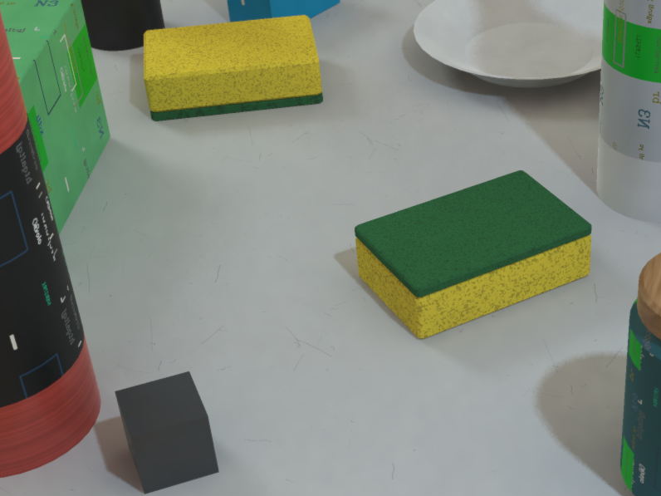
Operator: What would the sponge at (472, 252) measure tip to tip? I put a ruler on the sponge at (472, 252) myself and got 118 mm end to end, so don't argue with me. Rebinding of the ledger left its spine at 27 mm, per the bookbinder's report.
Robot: 118 mm
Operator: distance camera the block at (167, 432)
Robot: about 585 mm
